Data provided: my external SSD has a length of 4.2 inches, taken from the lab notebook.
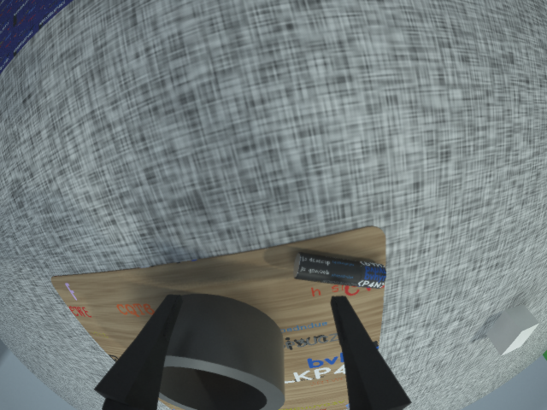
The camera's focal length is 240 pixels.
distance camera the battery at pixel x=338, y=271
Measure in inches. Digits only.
4.6
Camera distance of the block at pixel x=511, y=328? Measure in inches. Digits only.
5.7
